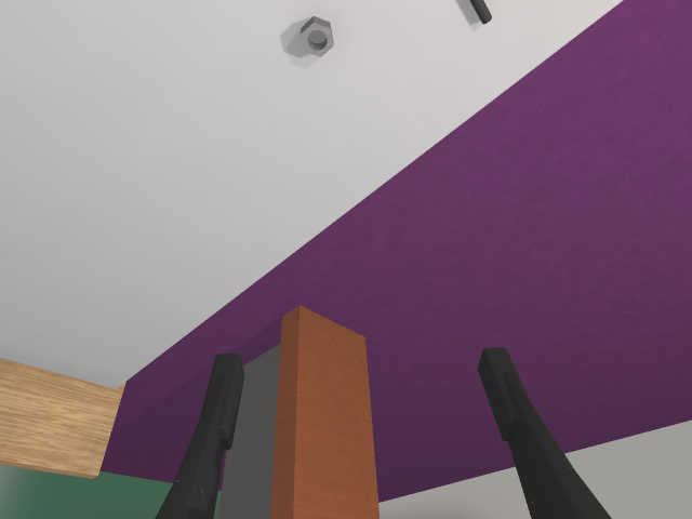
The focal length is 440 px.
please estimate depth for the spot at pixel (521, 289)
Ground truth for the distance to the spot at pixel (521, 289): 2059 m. 2059 m can't be right. It looks like about 2059 millimeters.
